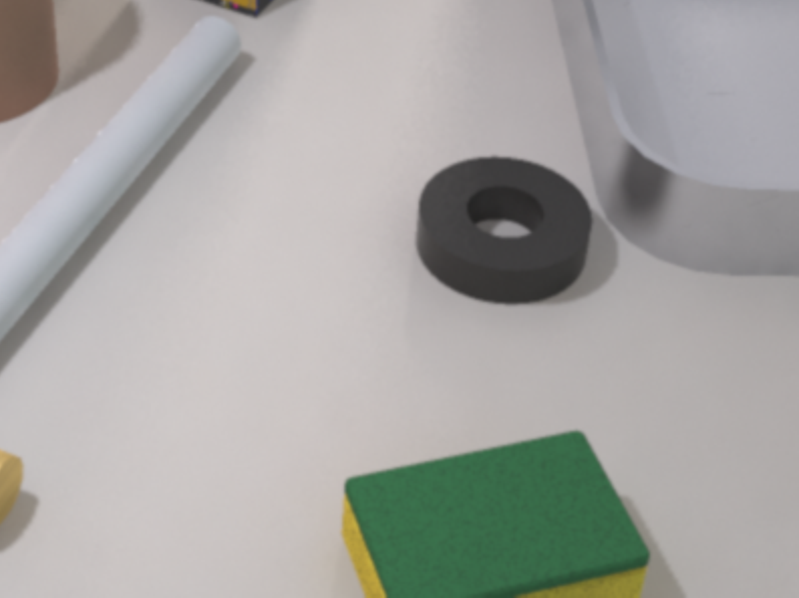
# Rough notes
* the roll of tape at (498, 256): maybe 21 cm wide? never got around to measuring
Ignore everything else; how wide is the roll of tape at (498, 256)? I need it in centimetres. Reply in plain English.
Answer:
About 7.1 cm.
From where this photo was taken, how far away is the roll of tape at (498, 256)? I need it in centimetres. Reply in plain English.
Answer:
67.9 cm, roughly.
